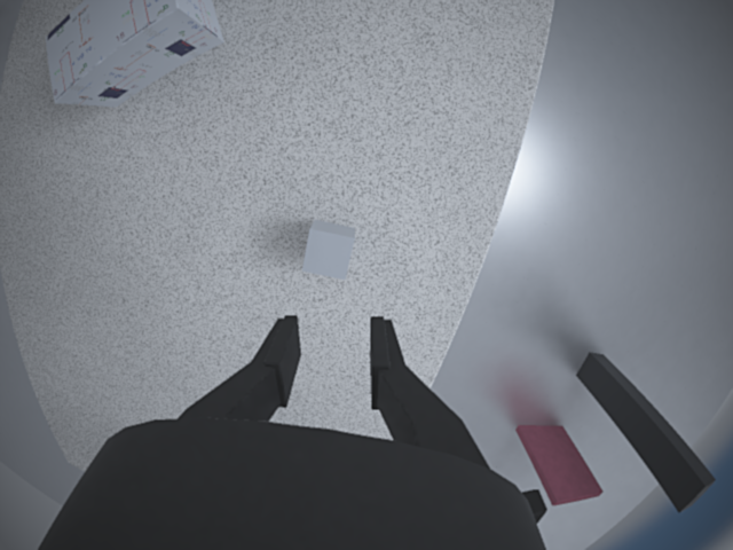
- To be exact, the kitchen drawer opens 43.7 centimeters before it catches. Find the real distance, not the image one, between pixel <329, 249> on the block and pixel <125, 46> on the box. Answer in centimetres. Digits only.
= 17.4
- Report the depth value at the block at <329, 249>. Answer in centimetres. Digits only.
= 19.8
